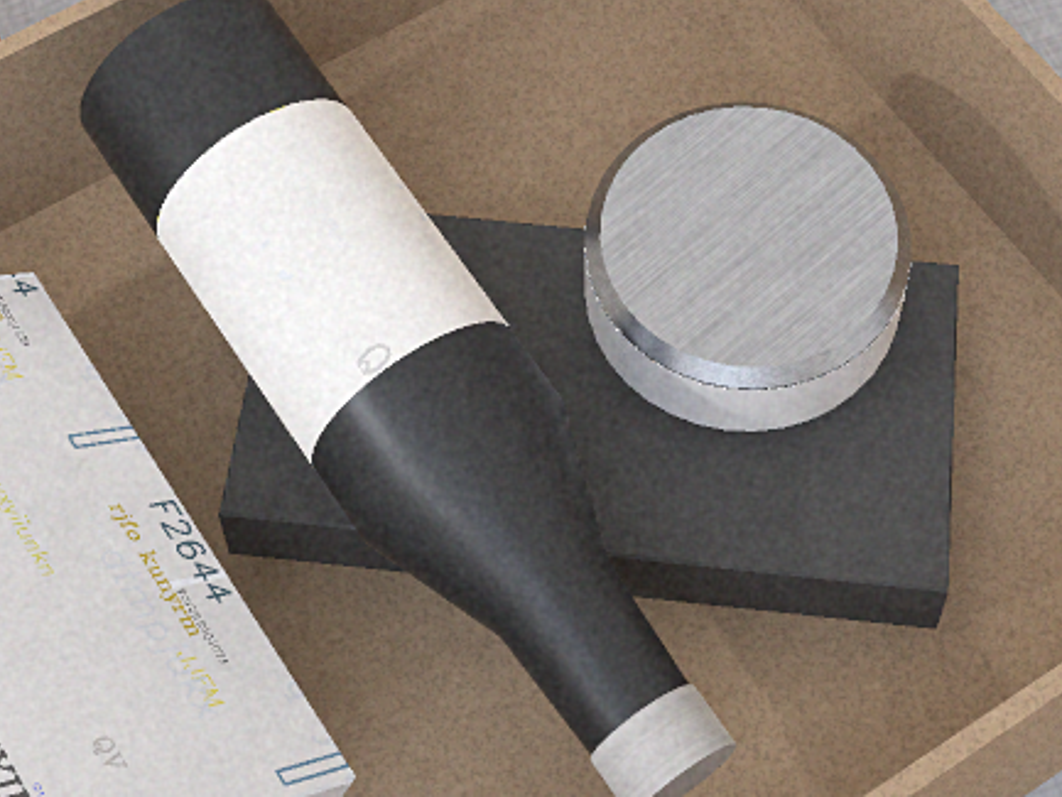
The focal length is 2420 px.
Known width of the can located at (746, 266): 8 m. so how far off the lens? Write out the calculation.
8 m can't be right, so I'll go by the picture.
Physical size ~ 8.3 cm
Endpoints: (584, 267), (908, 267)
Apparent size = 908 - 584 = 324 px
Distance from the camera = focal length * physical size / apparent size = 2420 * 8.3 / 324 = 62.0 cm
